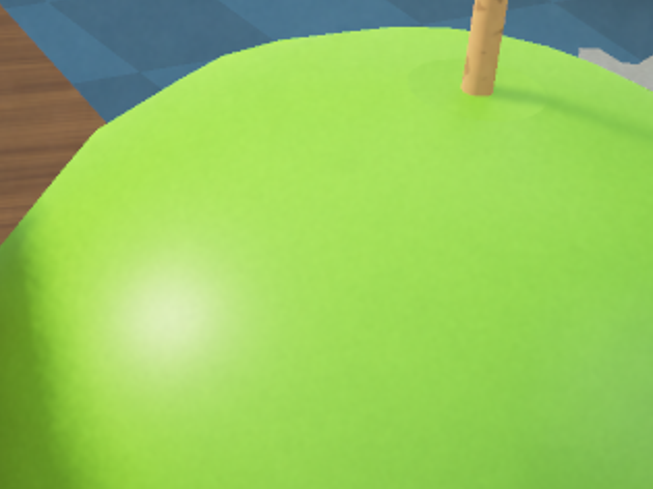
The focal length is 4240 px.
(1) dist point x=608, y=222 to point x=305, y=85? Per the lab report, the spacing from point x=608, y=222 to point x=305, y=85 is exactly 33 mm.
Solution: 33 mm
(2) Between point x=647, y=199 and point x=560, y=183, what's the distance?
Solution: 8 mm
